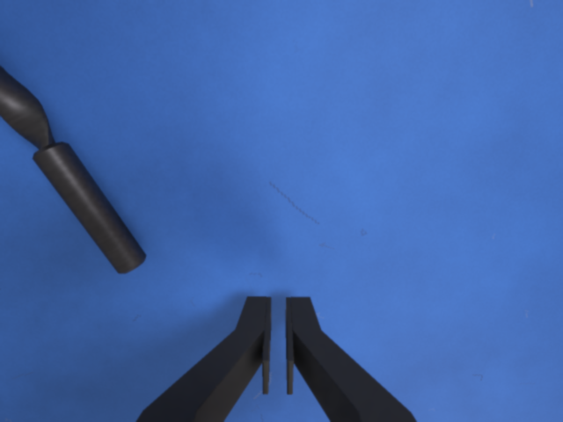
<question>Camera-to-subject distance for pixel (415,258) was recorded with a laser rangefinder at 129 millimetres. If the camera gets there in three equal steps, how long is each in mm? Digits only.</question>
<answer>43</answer>
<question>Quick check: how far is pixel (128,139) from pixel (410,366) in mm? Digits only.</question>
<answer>156</answer>
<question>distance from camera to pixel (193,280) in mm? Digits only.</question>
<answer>127</answer>
